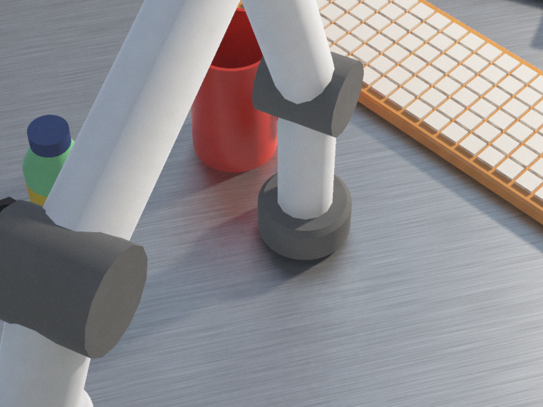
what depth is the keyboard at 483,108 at 41.5 in.
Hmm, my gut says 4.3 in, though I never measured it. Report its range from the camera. 41.5 in.
